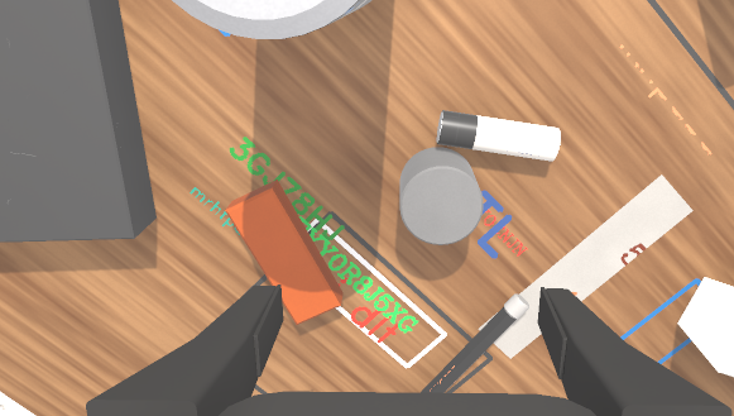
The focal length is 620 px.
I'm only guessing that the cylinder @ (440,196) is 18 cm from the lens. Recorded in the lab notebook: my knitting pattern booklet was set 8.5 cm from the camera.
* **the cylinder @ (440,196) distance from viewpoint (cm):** 24
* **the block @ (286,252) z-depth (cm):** 27
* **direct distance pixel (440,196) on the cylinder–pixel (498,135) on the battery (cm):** 3.6
